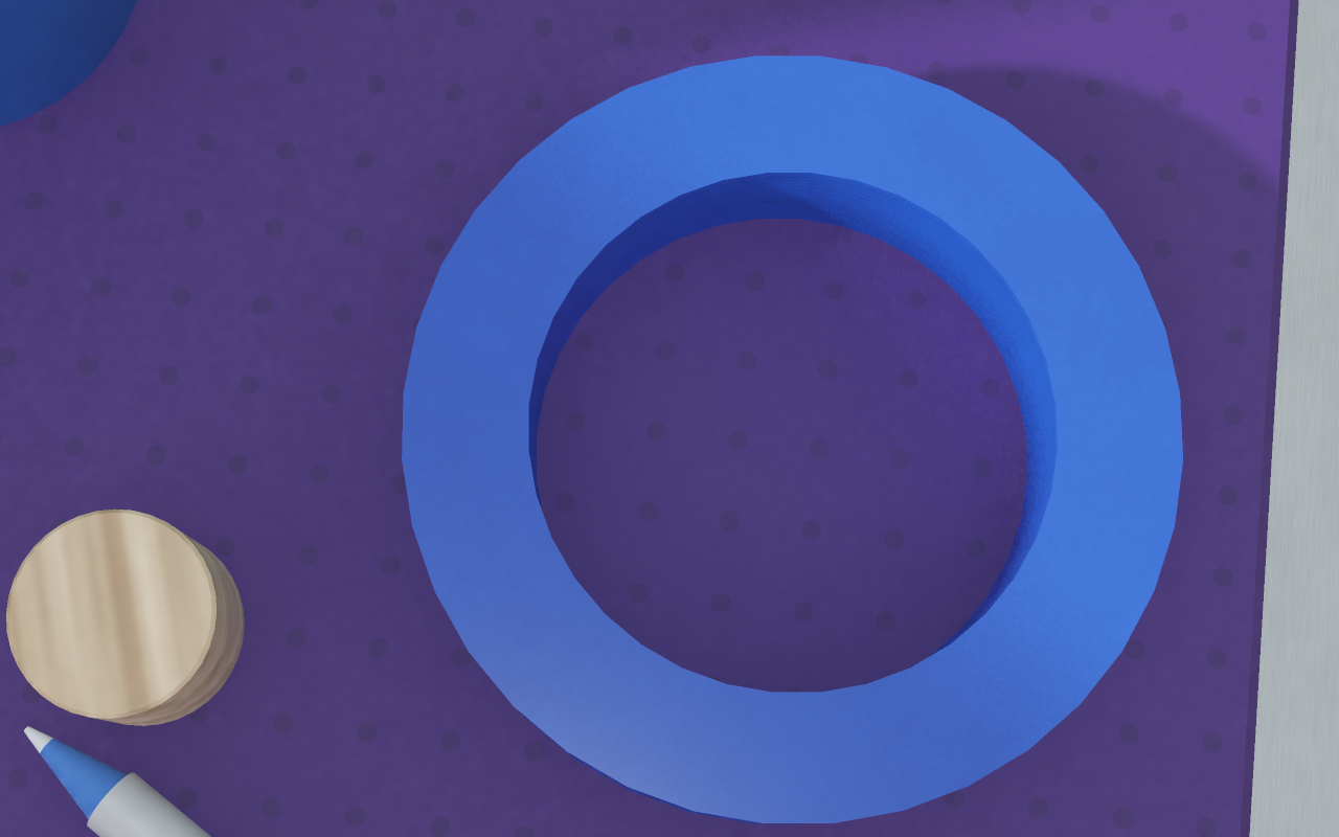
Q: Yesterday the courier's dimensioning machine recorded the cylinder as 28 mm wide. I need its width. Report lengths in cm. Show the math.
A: Real size = 2.8 cm, as given
So the width is 2.8 cm.
